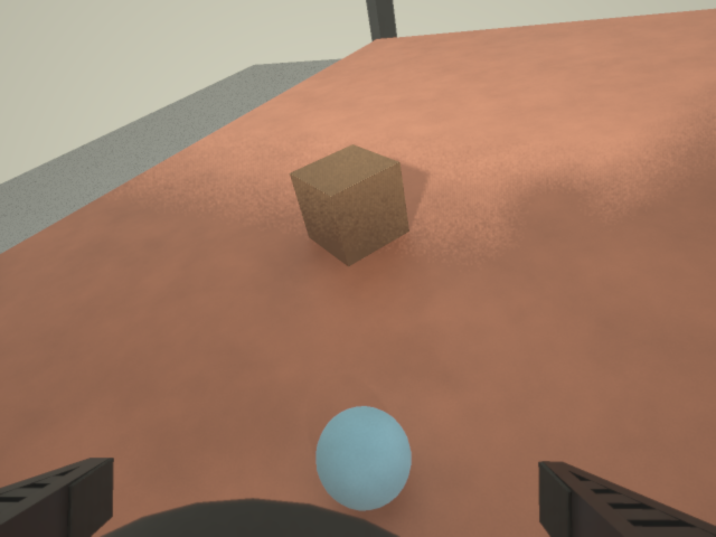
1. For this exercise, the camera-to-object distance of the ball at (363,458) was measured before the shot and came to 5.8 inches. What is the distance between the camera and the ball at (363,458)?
Relative to the camera, the ball at (363,458) sits at a depth of 5.8 inches.
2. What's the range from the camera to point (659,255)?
Seen from the camera, point (659,255) lies at a depth of 9.6 inches.
